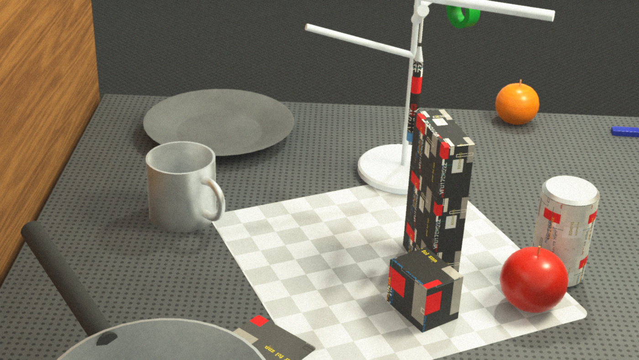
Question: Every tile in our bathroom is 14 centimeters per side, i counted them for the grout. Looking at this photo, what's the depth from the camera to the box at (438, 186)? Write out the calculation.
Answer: Actual size ≈ 16.3 cm
Opposite edges: (433, 252), (446, 112)
Size in pixels = √((446 - 433)² + (252 - 112)²) = 141 px
Focal length ≈ 960 px
Depth = focal length · actual size / size in pixels = 960 · 16.3 / 141 = 111.0 cm
